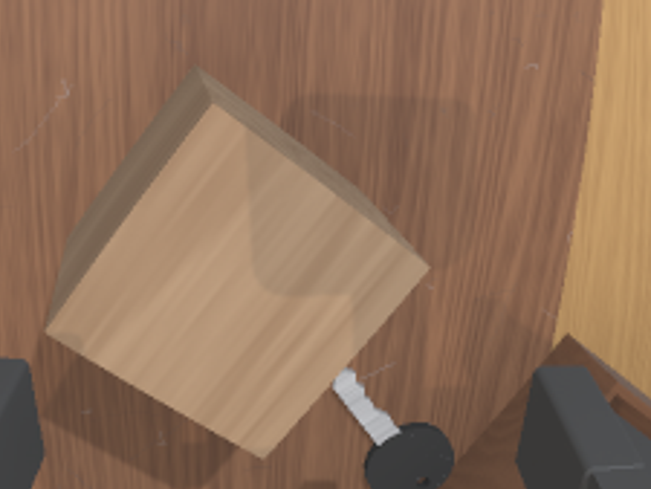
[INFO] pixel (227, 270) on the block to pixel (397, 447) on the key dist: 0.1 metres
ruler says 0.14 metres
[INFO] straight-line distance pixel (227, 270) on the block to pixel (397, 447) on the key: 0.14 metres
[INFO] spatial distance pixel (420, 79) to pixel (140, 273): 0.12 metres
